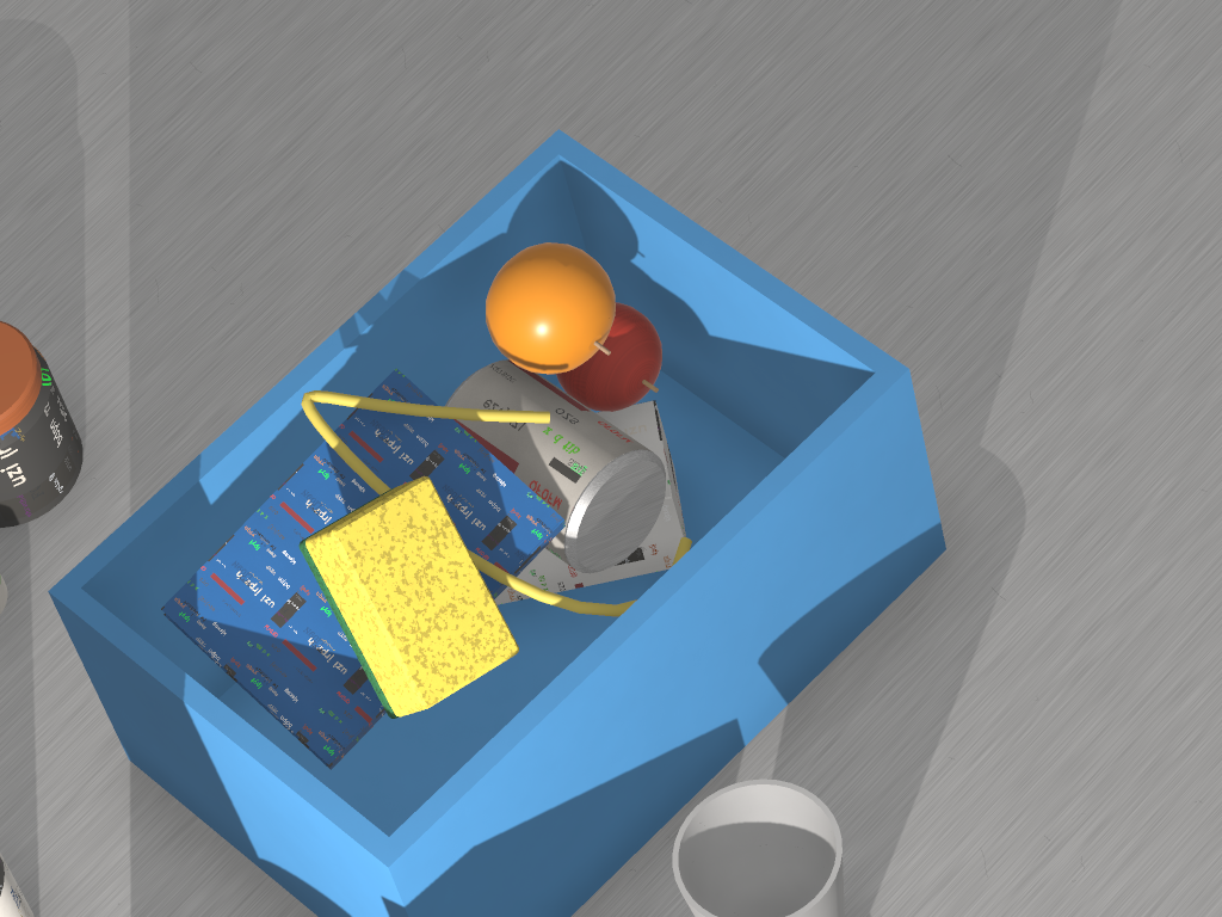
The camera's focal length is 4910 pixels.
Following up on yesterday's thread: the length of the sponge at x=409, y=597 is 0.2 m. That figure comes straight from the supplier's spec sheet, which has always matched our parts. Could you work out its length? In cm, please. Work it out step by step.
Actual size = 20.0 cm (from the question)
No estimate is needed, so the answer is 20.0 cm.
